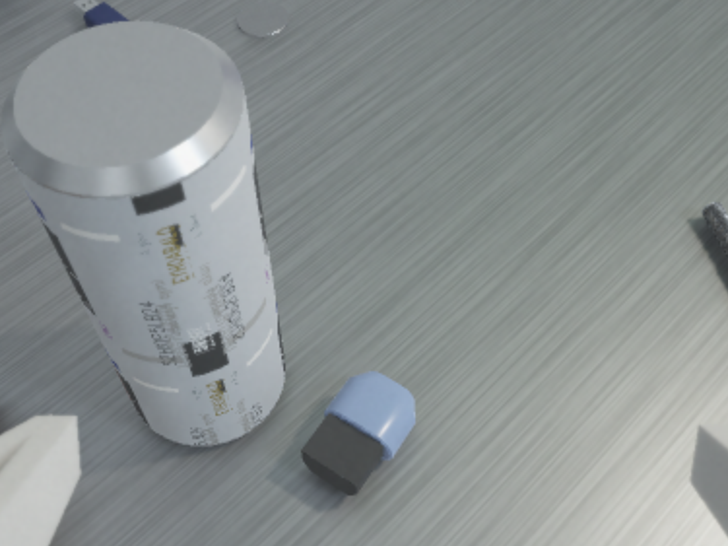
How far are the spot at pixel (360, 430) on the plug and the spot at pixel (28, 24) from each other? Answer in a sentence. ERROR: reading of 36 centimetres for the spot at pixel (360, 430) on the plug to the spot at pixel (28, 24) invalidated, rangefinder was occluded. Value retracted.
The segment joining the spot at pixel (360, 430) on the plug and the spot at pixel (28, 24) has a length of 26.6 centimetres.
